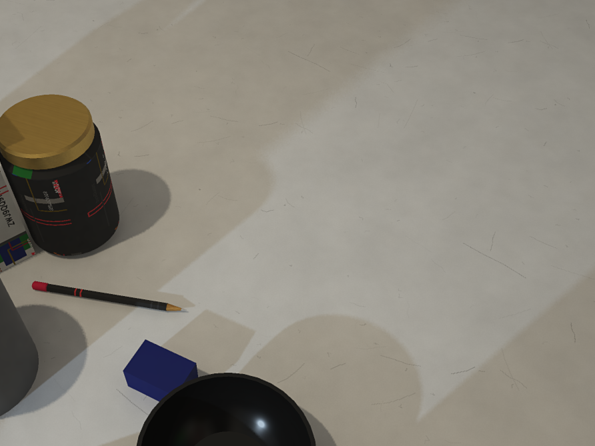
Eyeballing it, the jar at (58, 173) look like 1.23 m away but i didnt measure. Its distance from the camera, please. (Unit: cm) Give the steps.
Actual span ~ 12.9 cm
Edge pixels: (29, 98), (92, 249)
Span in pixels = sqrt((92 - 29)**2 + (249 - 98)**2) = 164 px
Focal length ~ 640 px
Depth = focal length * actual span / span in pixels = 640 * 12.9 / 164 = 50.3 cm
